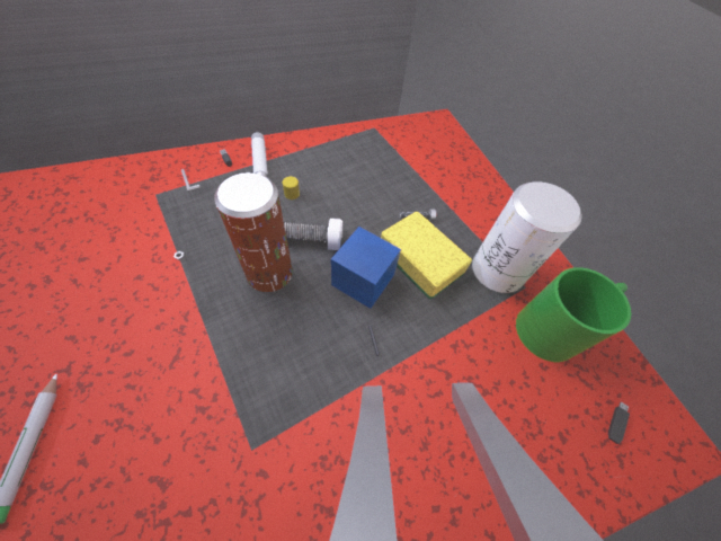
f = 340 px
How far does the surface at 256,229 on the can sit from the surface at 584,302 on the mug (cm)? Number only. 34.6
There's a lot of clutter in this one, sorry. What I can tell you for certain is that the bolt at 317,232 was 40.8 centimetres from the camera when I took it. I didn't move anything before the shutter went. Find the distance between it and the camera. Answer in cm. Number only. 40.8
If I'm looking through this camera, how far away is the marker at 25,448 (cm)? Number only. 28
